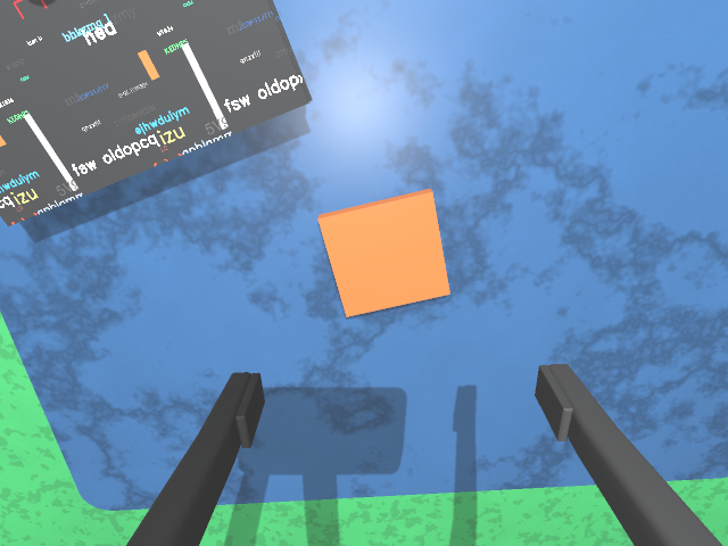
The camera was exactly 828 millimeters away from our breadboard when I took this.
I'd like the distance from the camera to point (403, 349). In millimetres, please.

approx. 223 millimeters

